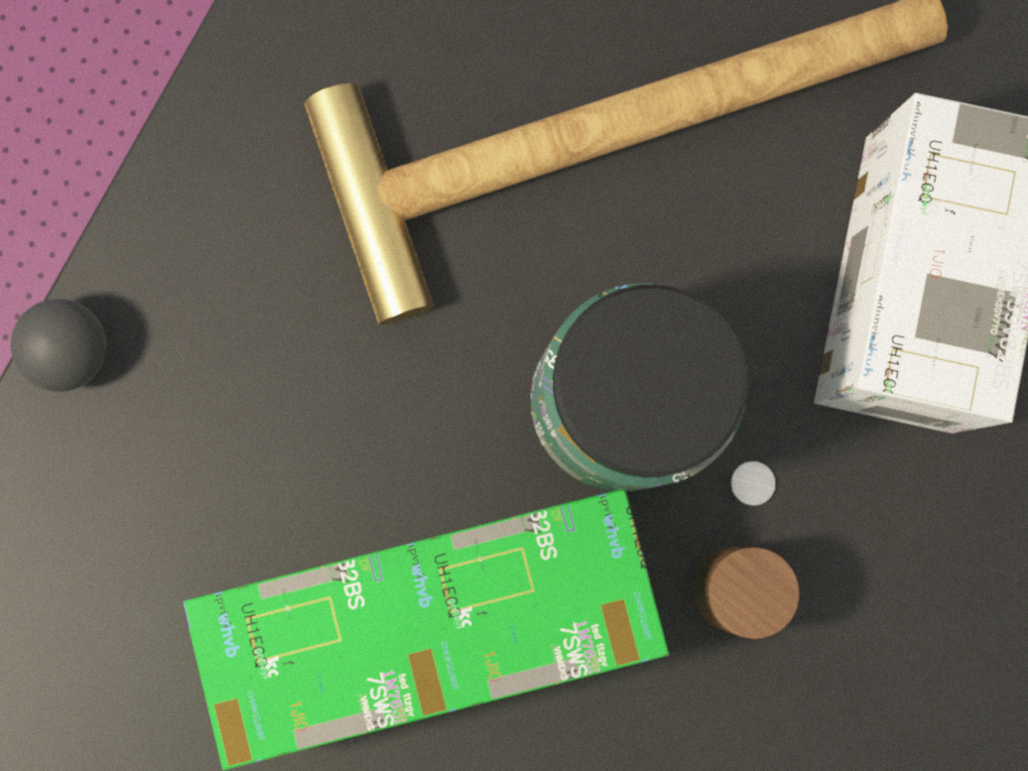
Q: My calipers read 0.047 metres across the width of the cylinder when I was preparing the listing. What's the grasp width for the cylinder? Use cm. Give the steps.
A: Actual span = 4.7 cm, as given
No estimate is needed, so the answer is 4.7 cm.
